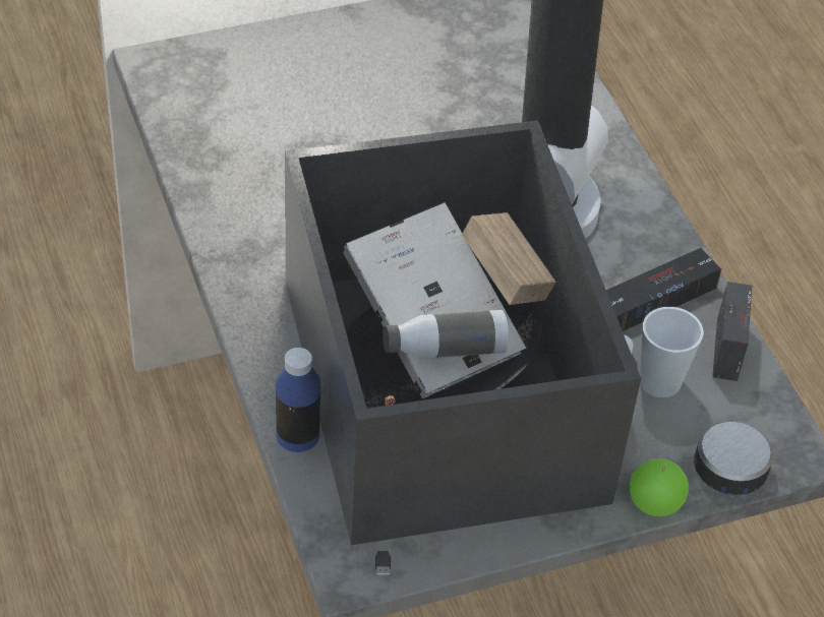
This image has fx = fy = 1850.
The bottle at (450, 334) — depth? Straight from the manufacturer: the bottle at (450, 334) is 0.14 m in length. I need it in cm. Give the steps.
True size ≈ 14.0 cm (as stated)
Edges: (382, 339), (507, 331)
Size in the image = √((507 - 382)² + (339 - 331)²) = 125 px
Depth = focal length × true size / size in the image = 1850 × 14.0 / 125 = 207.2 cm
